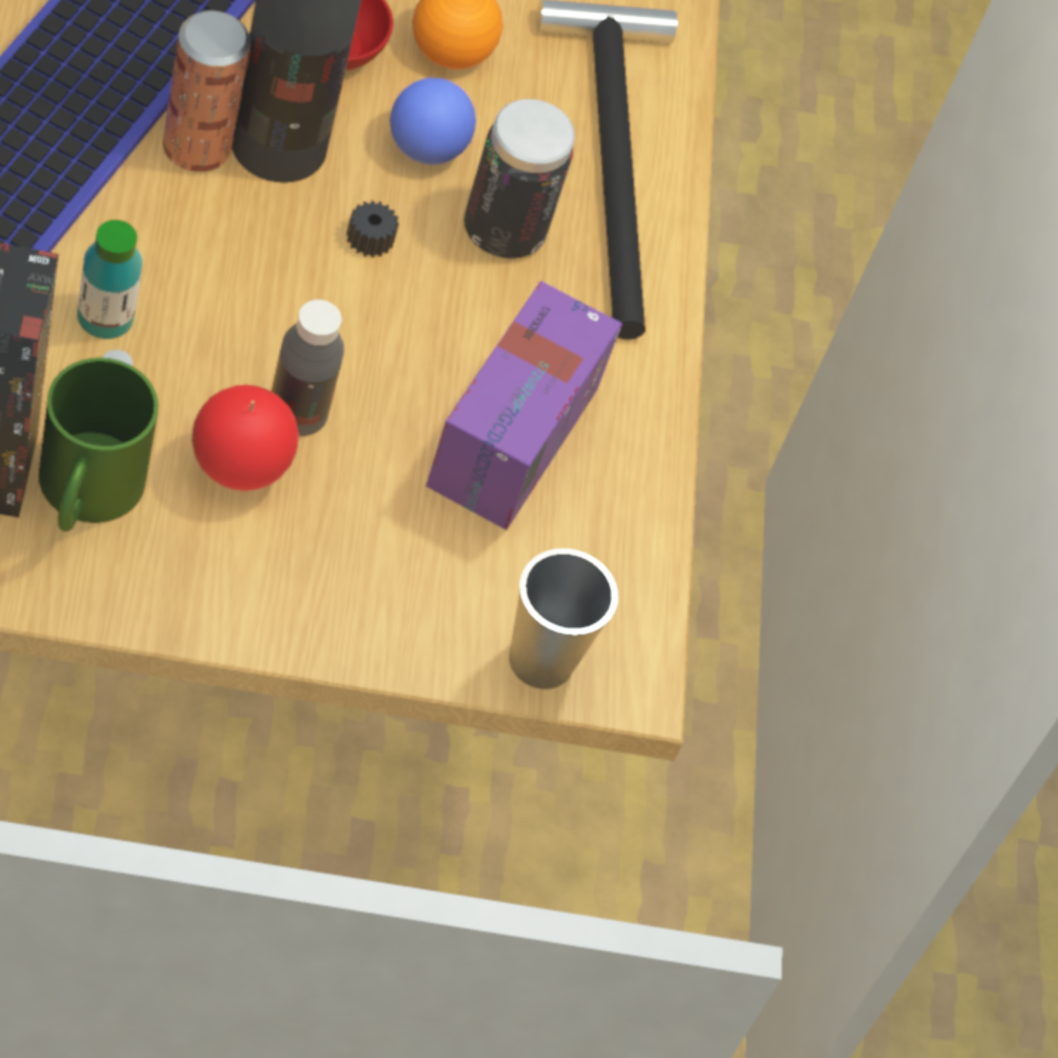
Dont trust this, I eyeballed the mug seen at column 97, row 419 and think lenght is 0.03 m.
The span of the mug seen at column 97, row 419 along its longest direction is 0.12 m.
